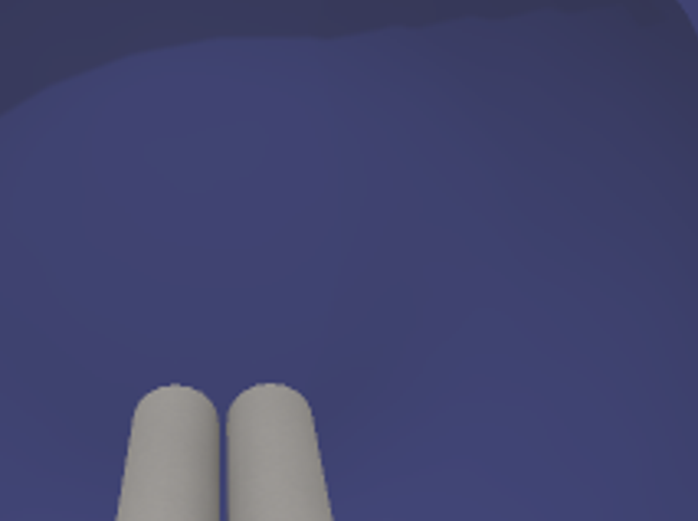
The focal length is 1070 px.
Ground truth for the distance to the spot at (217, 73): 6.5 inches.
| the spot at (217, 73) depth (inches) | 6.5 |
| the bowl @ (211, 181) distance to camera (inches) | 6.7 |
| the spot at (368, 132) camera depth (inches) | 6.7 |
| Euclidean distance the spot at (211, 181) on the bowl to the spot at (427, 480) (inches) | 2.5 |
